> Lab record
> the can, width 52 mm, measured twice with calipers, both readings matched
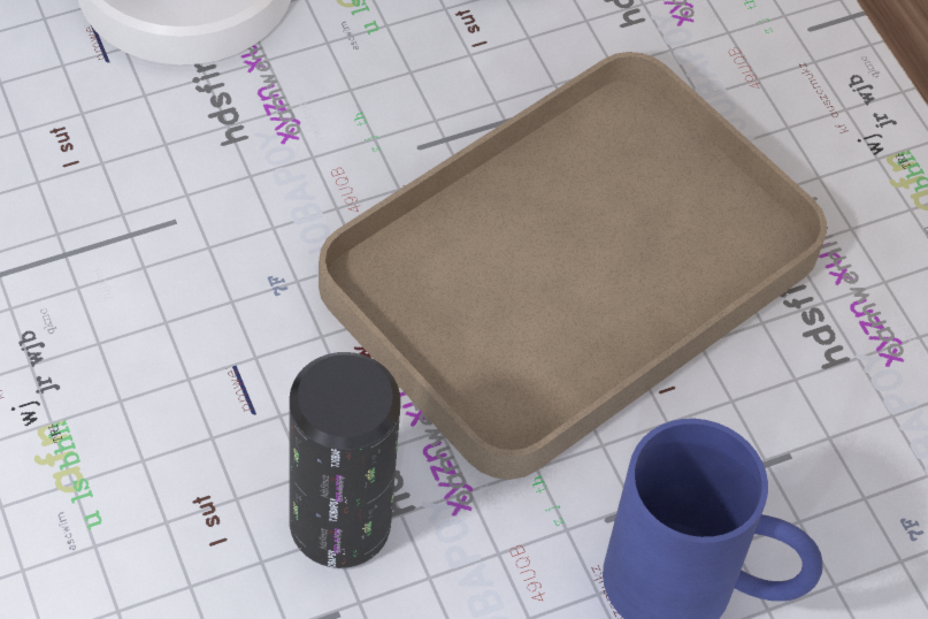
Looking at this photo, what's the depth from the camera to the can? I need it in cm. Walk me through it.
True size ≈ 5.2 cm (from the question)
Edges: (289, 460), (396, 460)
Size in pixels = 396 - 289 = 107 px
Focal length ≈ 2220 px
Depth = focal length * true size / size in pixels = 2220 * 5.2 / 107 = 107.9 cm
